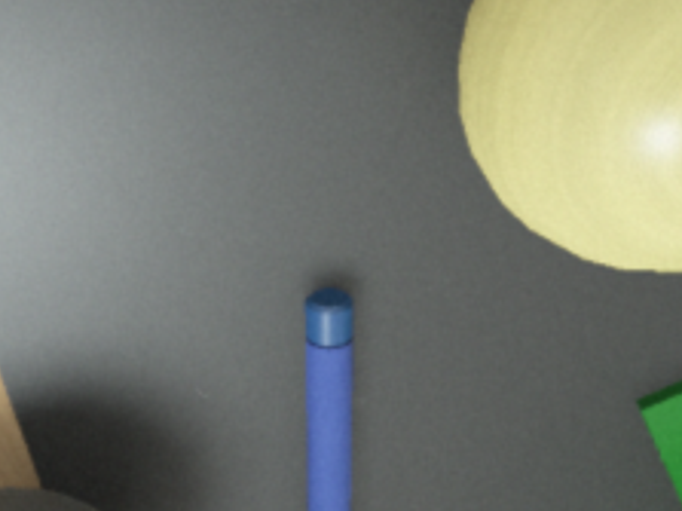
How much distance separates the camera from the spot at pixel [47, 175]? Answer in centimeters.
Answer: 18.7 centimeters
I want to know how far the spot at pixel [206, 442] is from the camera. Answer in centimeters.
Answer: 22.1 centimeters
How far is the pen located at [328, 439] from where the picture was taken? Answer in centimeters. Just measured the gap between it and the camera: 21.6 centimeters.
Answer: 21.6 centimeters
